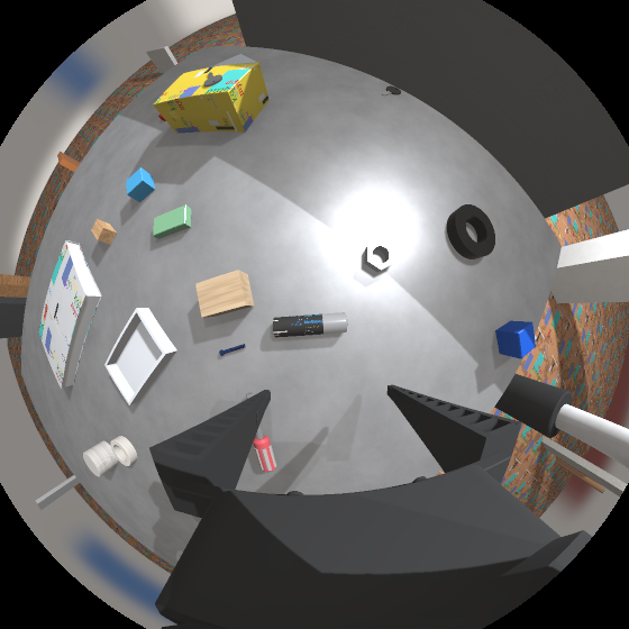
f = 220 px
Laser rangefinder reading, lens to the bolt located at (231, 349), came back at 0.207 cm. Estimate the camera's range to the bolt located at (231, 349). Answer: I think there's been a mix-up: it looks like 0.207 meters, not 0.207 cm.
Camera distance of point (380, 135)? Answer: 0.204 meters
